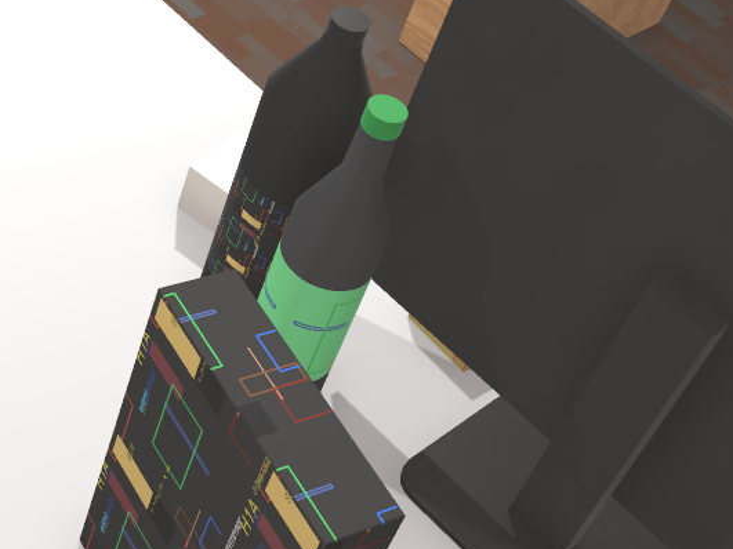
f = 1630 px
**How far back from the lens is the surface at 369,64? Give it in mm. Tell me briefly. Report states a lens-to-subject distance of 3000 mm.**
The camera is separated from the surface at 369,64 by 3000 mm.

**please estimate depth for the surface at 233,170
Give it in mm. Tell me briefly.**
The camera sees the surface at 233,170 at a depth of 1440 mm.

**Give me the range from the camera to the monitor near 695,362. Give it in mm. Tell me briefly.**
Seen from the camera, the monitor near 695,362 lies at a depth of 1138 mm.

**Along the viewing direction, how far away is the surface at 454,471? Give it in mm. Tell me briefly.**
The camera is separated from the surface at 454,471 by 1333 mm.

